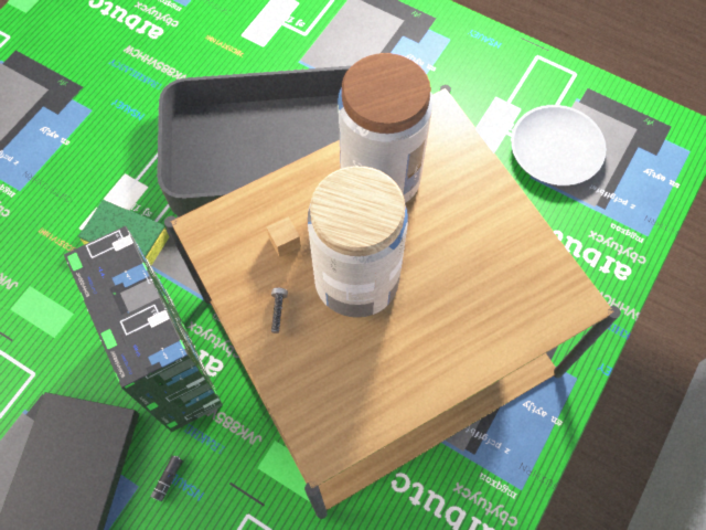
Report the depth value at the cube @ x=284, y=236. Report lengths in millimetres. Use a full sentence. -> The cube @ x=284, y=236 has a depth from the camera of 712 mm.
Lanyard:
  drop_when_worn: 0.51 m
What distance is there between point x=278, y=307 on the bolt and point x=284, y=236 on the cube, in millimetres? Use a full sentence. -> The vector from point x=278, y=307 on the bolt to point x=284, y=236 on the cube has a length of 68 mm.
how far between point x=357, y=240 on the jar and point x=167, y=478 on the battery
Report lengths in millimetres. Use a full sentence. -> A string stretched from point x=357, y=240 on the jar to point x=167, y=478 on the battery would measure 431 mm.
